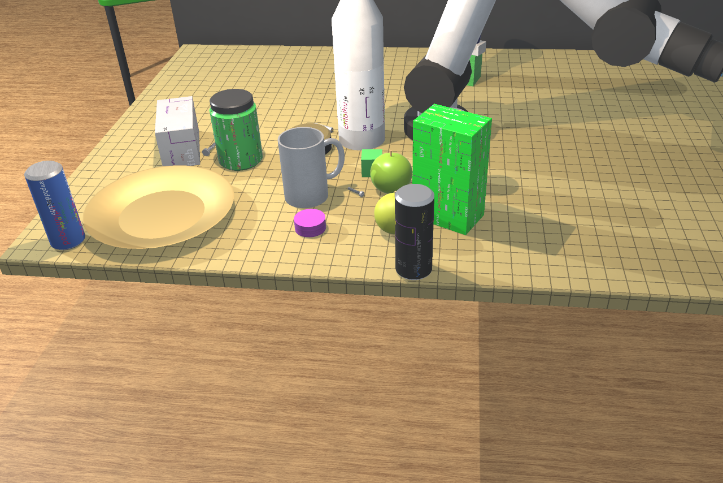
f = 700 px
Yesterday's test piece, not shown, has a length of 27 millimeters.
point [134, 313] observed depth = 1870 millimeters
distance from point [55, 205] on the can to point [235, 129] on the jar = 323 millimeters
